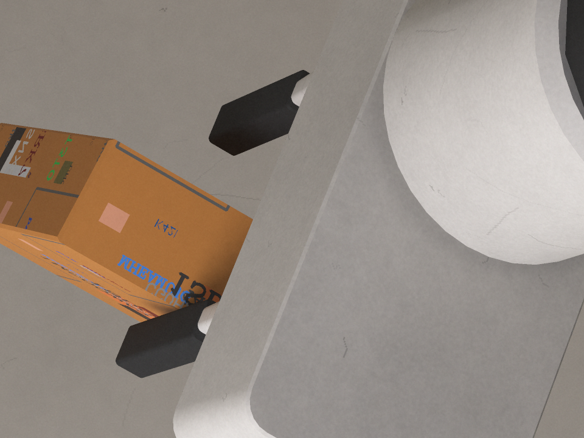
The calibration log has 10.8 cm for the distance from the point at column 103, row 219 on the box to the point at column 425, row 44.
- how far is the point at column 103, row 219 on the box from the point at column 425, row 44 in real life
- I get 10.8 cm.
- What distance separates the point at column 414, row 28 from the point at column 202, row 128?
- I get 56.6 cm.
